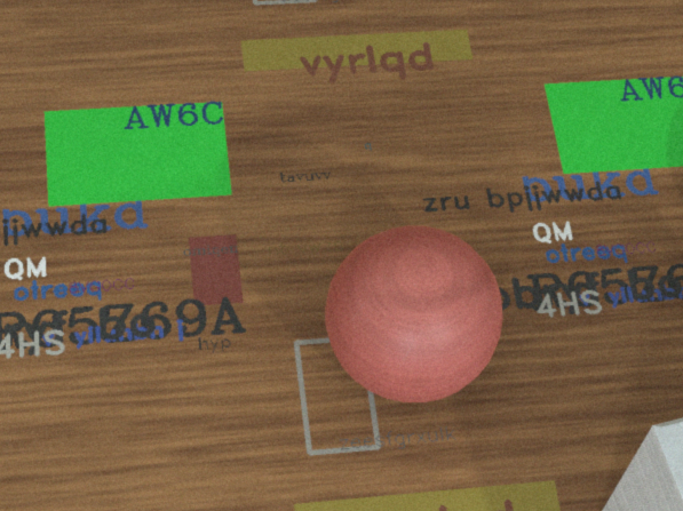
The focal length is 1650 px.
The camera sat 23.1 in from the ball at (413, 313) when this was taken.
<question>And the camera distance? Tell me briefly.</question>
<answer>According to the information above, 23.1 in.</answer>
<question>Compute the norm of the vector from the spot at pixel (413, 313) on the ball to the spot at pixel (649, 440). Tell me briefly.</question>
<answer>I get 3.7 in.</answer>
